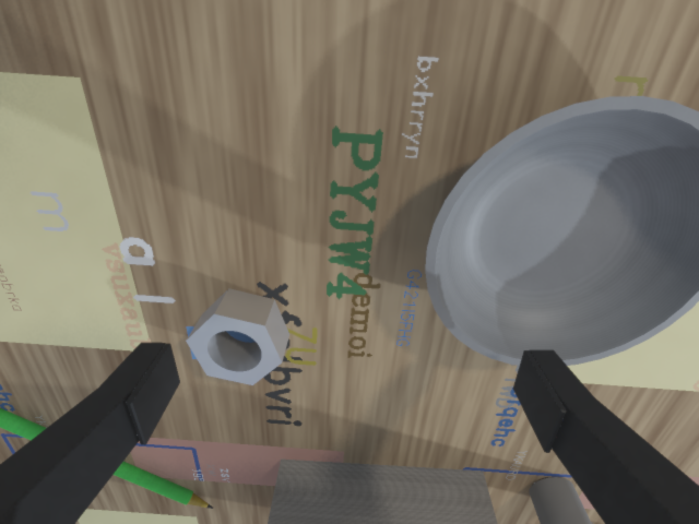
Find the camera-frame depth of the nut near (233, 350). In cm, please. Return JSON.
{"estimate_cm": 15.8}
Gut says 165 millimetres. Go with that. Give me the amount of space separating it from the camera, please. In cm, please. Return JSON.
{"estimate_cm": 15.8}
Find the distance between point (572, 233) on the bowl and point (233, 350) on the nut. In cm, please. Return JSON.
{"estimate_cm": 13.6}
